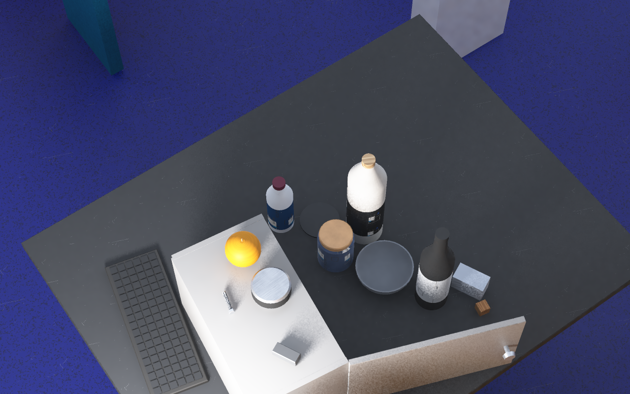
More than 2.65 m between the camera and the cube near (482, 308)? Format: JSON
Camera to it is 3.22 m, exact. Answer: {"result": true}
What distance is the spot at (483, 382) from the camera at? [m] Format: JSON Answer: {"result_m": 3.14}
